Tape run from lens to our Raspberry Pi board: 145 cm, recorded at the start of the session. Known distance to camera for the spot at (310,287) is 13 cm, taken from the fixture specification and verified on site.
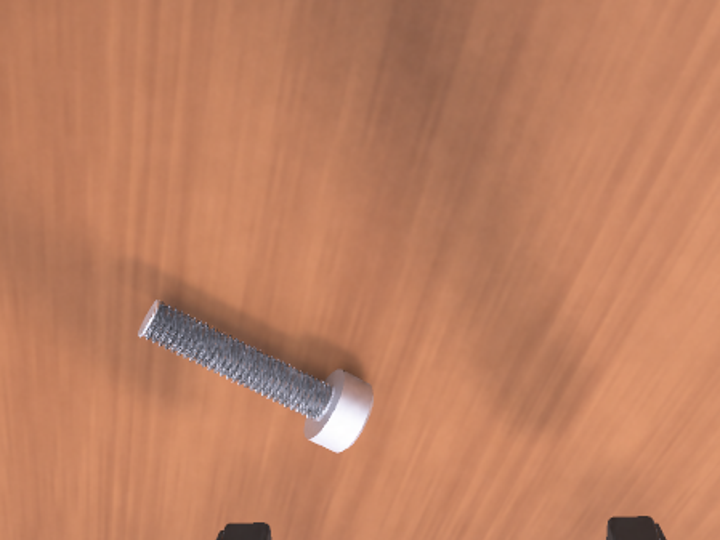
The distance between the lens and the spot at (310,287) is 13 cm.
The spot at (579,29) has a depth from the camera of 10 cm.
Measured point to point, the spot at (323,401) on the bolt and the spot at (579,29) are 6 cm apart.
